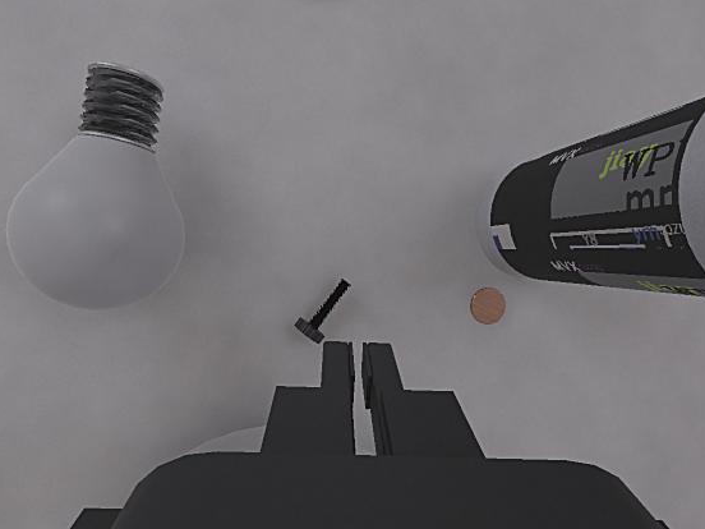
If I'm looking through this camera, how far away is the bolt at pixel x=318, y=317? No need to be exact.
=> Around 18 centimetres.
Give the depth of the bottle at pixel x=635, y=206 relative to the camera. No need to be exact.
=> Around 12 centimetres.
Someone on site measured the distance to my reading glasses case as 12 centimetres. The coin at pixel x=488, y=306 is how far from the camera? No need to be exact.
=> Around 21 centimetres.
